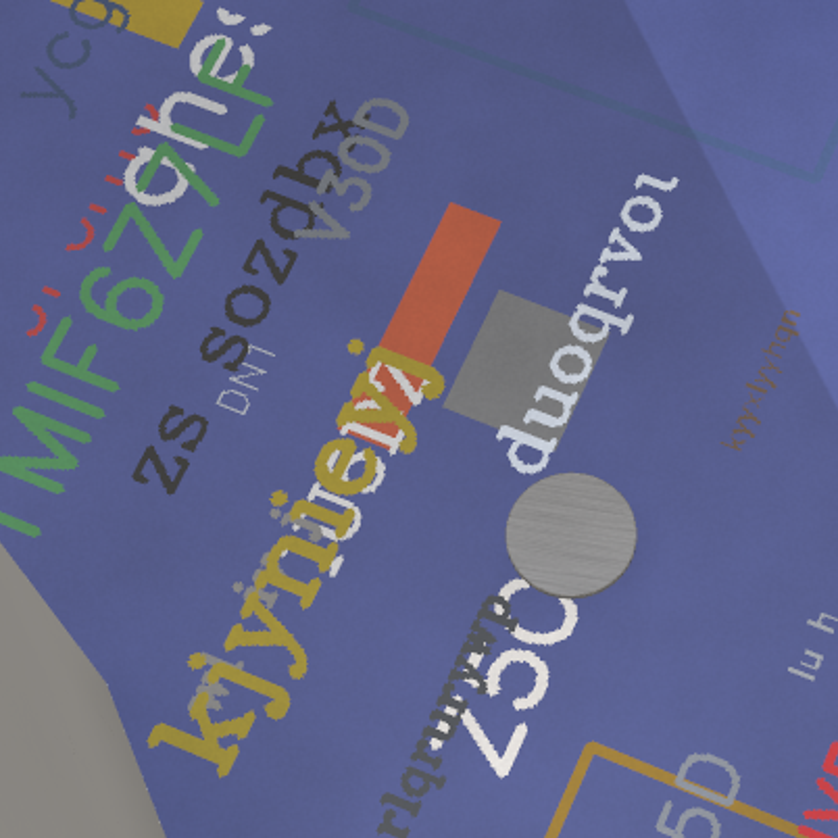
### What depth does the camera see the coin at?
423 millimetres from the camera.

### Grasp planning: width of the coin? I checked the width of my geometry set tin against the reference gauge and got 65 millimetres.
That'd be about 24 millimetres.

